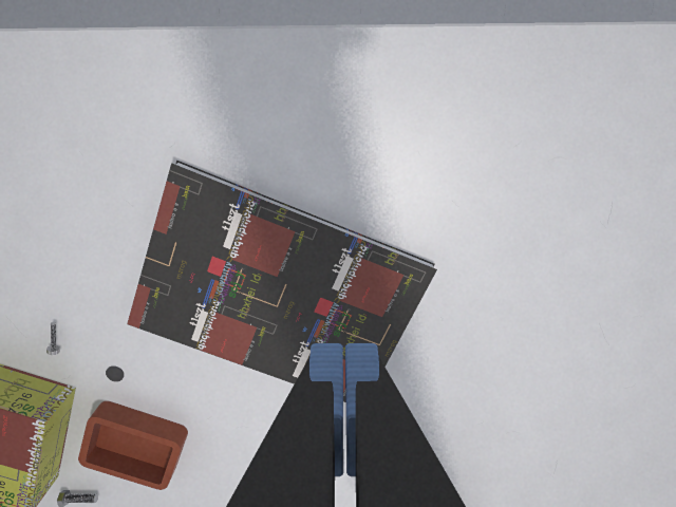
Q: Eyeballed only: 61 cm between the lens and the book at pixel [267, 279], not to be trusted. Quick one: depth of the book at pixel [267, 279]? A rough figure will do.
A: 43 cm
